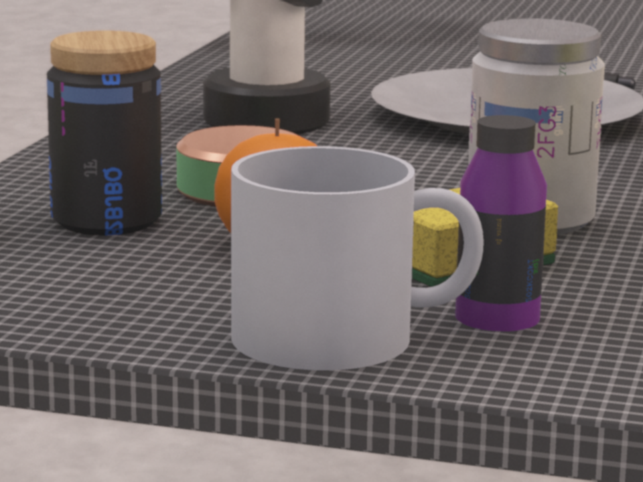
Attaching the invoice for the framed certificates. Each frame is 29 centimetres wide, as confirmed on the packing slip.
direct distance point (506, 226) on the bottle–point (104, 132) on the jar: 27 centimetres.
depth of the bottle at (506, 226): 94.9 centimetres.
